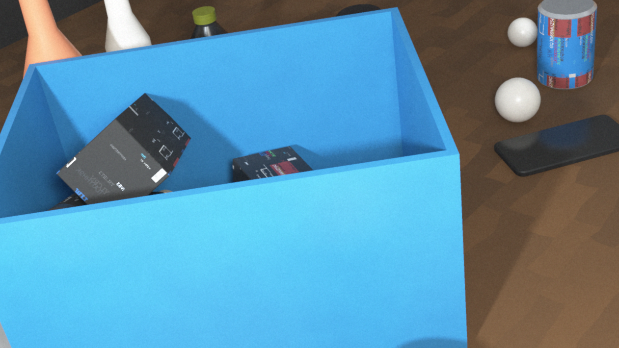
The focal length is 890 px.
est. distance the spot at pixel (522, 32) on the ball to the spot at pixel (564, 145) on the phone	27.4 centimeters
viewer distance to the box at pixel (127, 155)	80.9 centimeters
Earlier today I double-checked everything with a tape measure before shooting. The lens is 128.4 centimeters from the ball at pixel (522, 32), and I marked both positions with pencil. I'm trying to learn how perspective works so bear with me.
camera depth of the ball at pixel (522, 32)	128.4 centimeters
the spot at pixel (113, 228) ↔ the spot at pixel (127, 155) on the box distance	11.5 centimeters
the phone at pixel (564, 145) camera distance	106.9 centimeters
